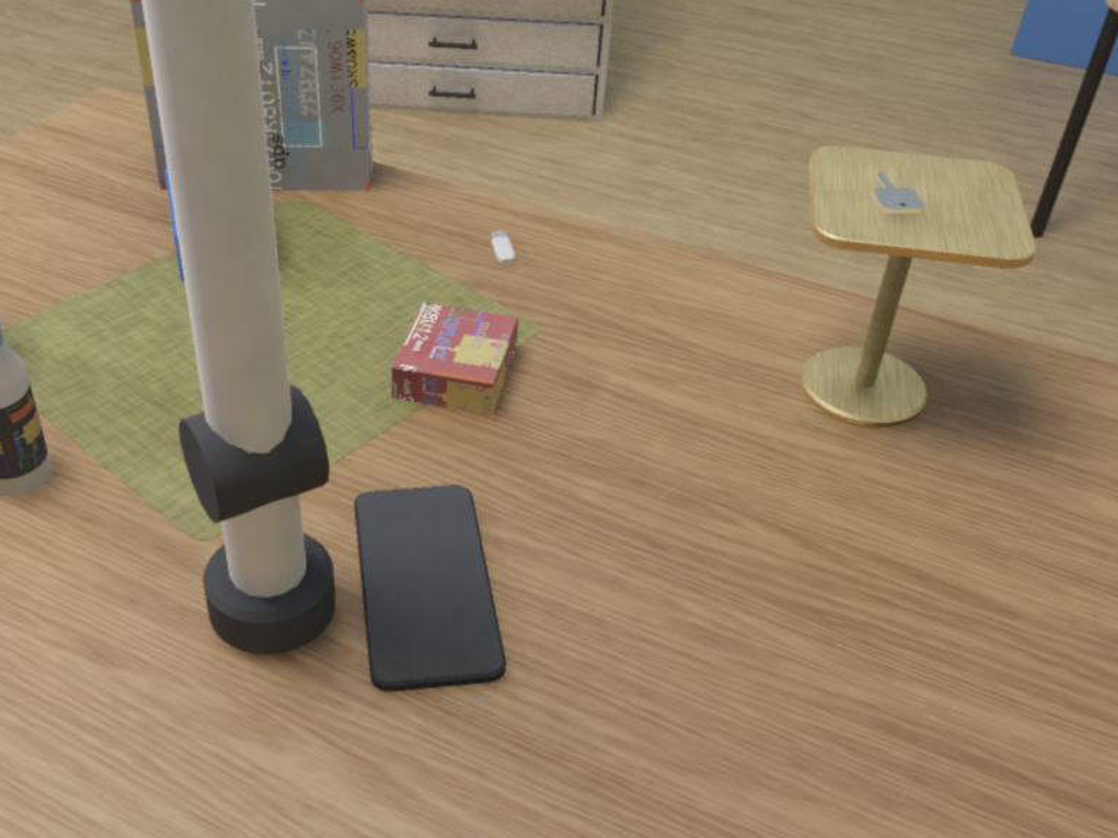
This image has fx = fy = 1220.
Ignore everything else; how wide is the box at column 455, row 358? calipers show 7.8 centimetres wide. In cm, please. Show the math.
True size ≈ 7.8 cm (your figure)
No estimate is needed, so the answer is 7.8 cm.
